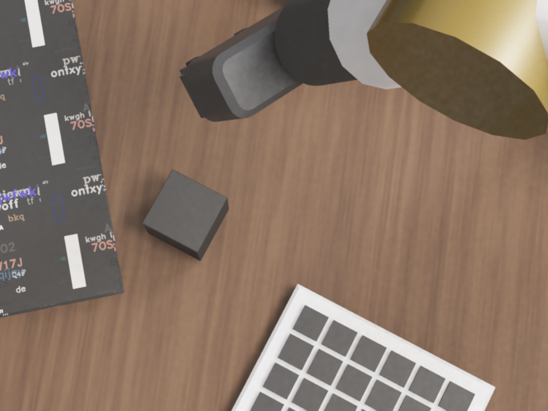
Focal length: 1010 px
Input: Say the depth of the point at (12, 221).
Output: Around 24 in.
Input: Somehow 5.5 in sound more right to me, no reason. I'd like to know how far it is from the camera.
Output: Around 24 in.
